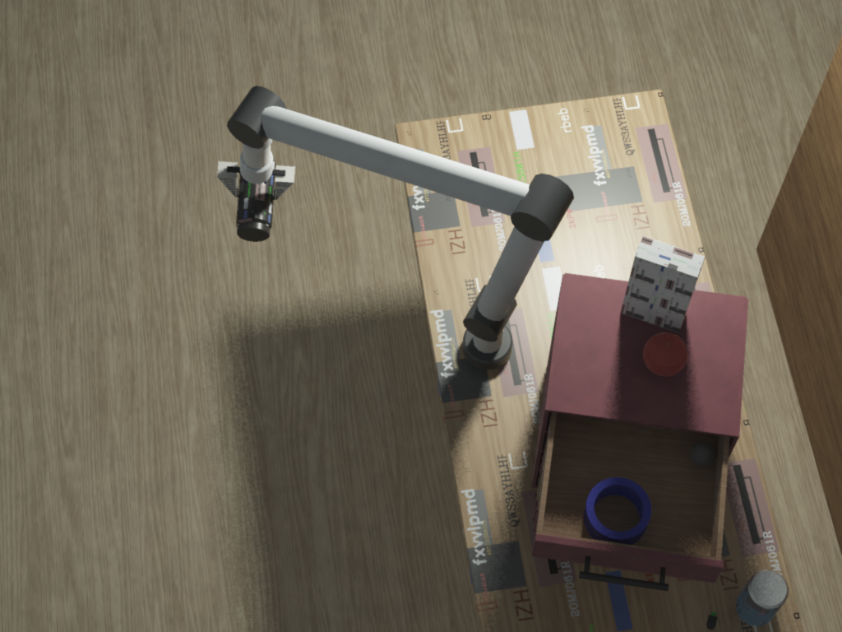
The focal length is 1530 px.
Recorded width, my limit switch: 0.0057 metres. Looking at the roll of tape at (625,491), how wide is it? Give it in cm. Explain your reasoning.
Depth ≈ 235.3 cm
Opposite edges: (585, 505), (650, 514)
Span in pixels = √((650 − 585)² + (514 − 505)²) = 66 px
True span = depth × span in pixels / focal length = 235.3 × 66 / 1530 = 10.2 cm
